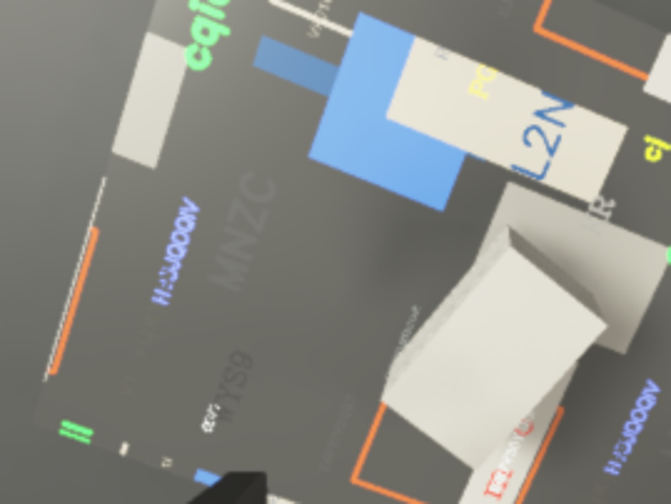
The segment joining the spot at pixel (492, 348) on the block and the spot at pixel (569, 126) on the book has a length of 5.1 centimeters.
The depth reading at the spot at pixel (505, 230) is 17.7 centimeters.
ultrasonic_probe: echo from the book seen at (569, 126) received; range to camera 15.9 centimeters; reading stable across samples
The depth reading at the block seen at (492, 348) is 14.9 centimeters.
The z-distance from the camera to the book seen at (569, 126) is 15.9 centimeters.
